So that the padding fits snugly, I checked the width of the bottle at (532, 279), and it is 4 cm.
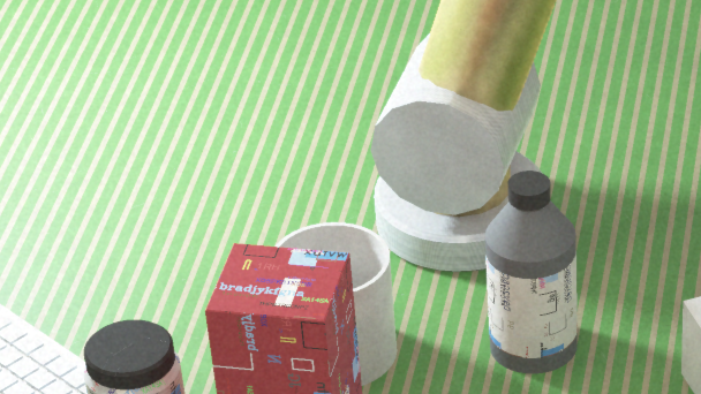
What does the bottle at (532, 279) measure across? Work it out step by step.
Actual size ~ 4.0 cm (given)
So the width is 4.0 cm.
